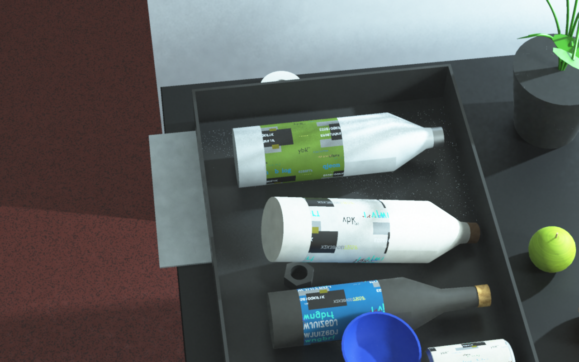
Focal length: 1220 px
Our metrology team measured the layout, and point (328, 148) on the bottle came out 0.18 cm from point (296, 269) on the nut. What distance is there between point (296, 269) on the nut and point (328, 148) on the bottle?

I think there's been a mix-up: it looks like 0.18 m, not 0.18 cm.

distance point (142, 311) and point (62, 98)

0.64 m

